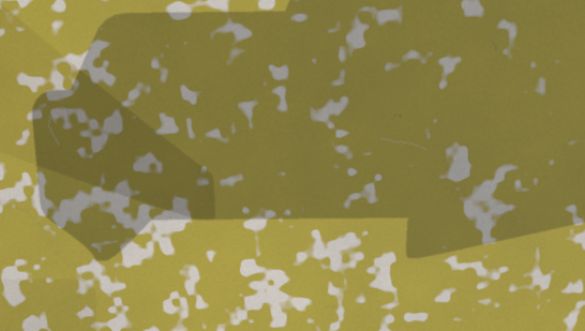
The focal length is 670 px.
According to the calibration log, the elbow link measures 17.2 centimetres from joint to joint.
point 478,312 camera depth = 20.1 centimetres
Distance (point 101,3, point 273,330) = 10.4 centimetres
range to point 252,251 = 19.1 centimetres
